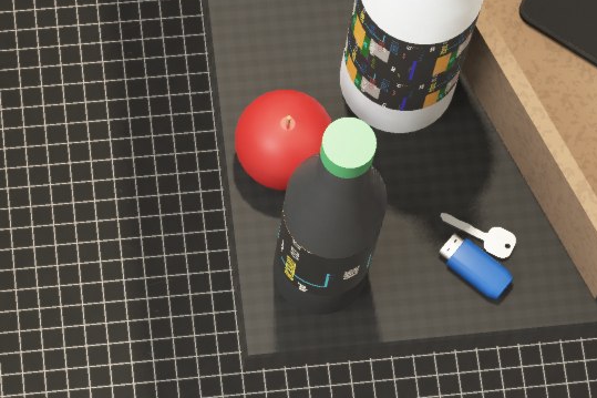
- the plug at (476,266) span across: 0.02 meters
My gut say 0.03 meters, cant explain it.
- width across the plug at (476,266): 0.02 meters
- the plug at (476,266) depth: 1.65 meters
